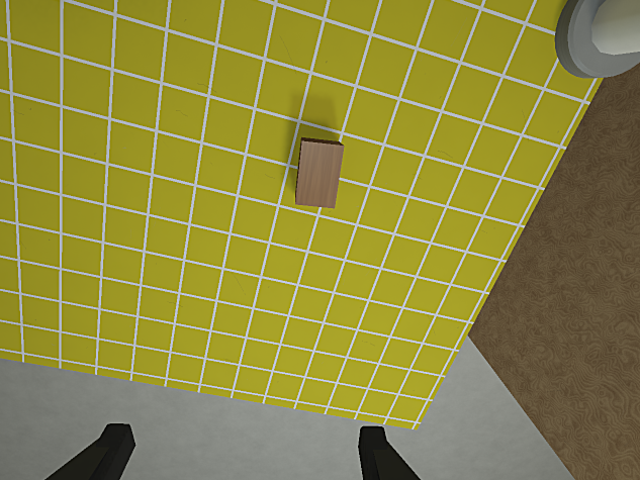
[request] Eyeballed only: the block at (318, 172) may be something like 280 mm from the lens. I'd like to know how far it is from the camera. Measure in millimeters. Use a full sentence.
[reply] The block at (318, 172) is at a depth of 335 mm.
